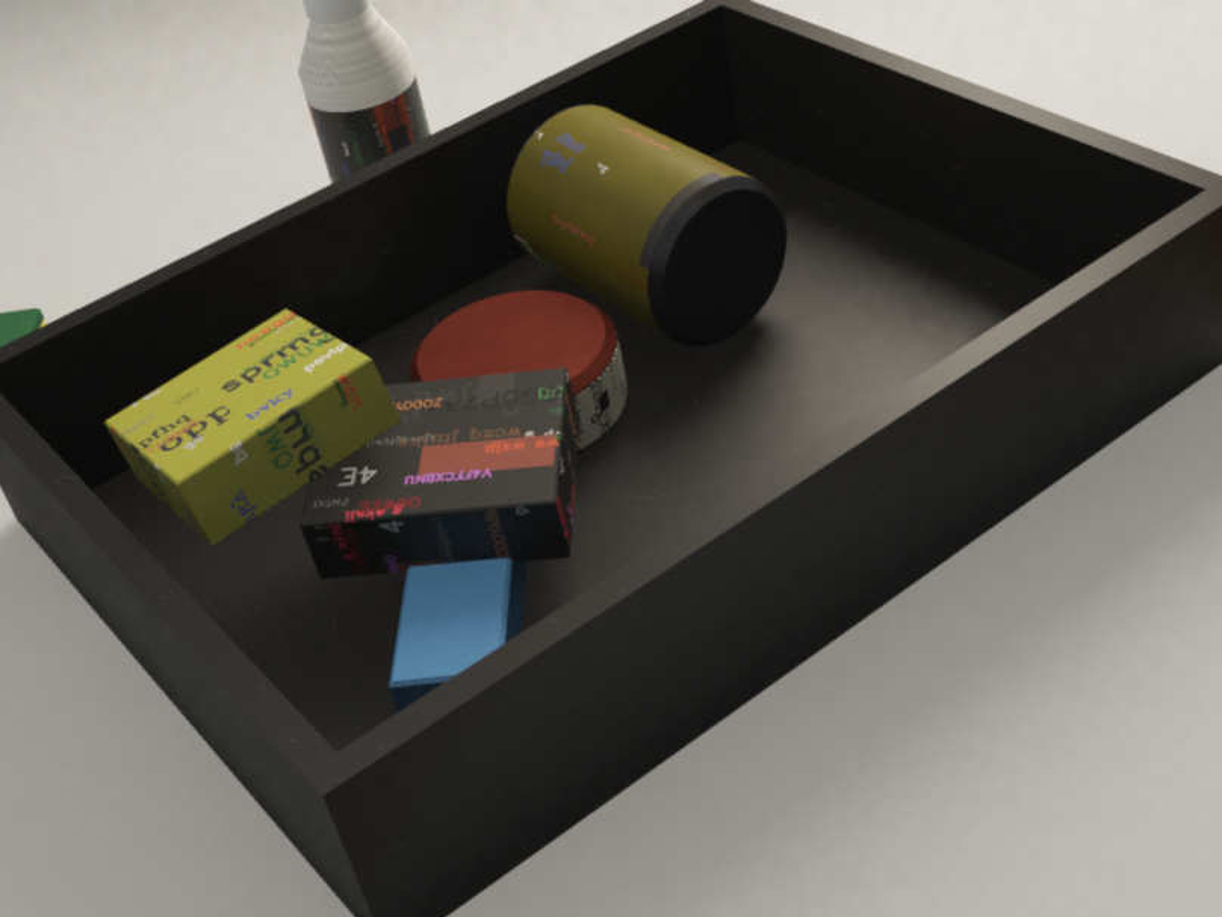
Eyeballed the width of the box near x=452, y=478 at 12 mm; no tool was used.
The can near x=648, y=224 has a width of 71 mm.
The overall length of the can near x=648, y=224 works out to 126 mm.
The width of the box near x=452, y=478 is 95 mm.
